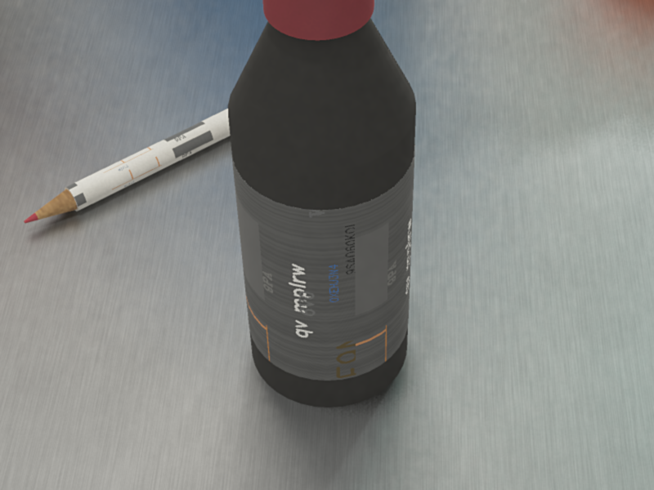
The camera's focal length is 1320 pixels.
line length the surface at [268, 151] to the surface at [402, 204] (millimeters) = 48
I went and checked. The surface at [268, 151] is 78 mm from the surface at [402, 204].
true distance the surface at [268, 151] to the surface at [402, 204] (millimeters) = 78
